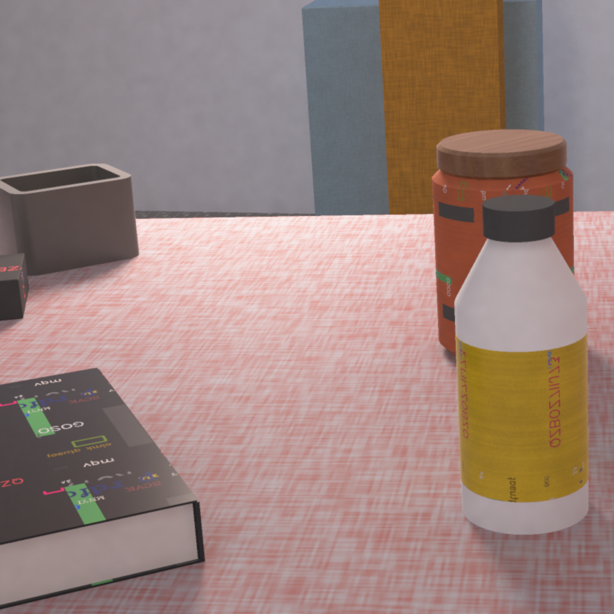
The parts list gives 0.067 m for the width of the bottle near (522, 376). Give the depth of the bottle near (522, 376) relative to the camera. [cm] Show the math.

Actual span ≈ 6.7 cm, as given
Edge pixels: (456, 366), (587, 363)
Span in the image = √((587 - 456)² + (366 - 363)²) = 131 px
Focal length ≈ 1440 px
Depth = focal length · actual span / span in the image = 1440 · 6.7 / 131 = 73.6 cm
